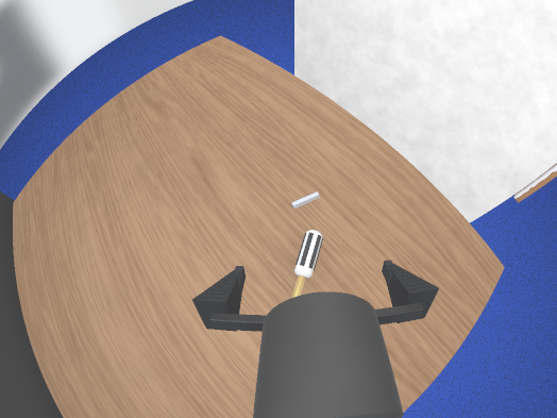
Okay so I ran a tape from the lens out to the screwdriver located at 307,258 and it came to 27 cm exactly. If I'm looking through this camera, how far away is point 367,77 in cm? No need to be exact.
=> Around 62 cm
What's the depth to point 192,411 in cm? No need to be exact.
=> Around 22 cm
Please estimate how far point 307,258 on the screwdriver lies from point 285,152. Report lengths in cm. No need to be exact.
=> Around 17 cm
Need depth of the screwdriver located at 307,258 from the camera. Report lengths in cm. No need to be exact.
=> 27 cm
